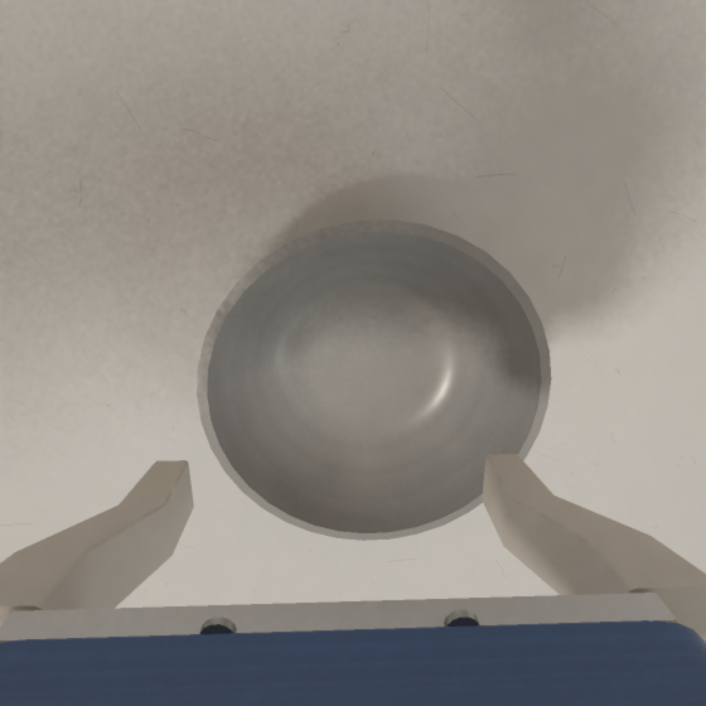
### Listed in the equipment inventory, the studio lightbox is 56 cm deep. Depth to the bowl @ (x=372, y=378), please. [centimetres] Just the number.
17.7

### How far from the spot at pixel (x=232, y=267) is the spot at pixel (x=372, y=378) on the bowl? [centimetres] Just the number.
6.1

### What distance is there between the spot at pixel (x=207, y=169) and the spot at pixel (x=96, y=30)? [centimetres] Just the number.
4.5

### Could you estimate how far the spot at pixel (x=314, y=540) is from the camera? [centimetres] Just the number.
20.8

